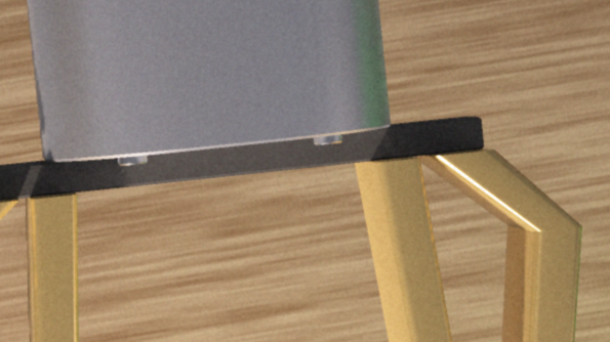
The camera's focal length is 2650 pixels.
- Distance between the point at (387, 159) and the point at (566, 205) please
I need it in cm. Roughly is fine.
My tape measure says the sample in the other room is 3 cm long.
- Approximately 37 cm.
